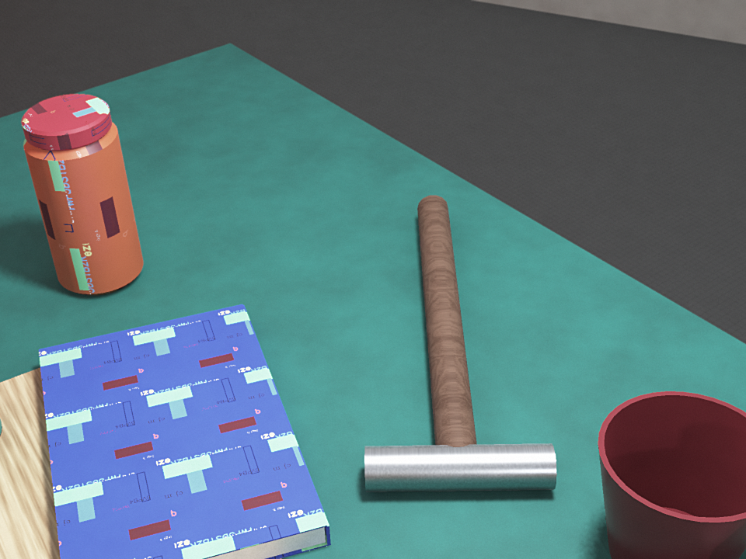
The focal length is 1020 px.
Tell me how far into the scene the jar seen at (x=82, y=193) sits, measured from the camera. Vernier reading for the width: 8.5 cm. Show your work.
Real span = 8.5 cm (from the question)
Endpoints: (39, 205), (128, 183)
Apparent span = sqrt((128 - 39)^2 + (205 - 183)^2) = 92 px
Depth = focal length * real span / apparent span = 1020 * 8.5 / 92 = 94.2 cm
